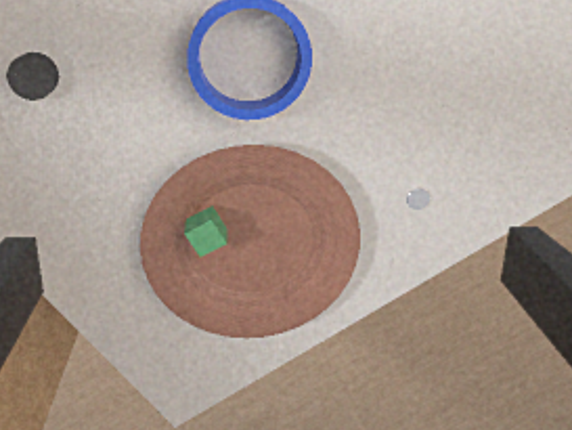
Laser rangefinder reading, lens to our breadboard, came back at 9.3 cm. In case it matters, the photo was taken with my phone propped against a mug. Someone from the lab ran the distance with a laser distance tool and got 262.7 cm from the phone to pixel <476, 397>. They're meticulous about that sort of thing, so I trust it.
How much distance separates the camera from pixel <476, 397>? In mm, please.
2627 millimeters.
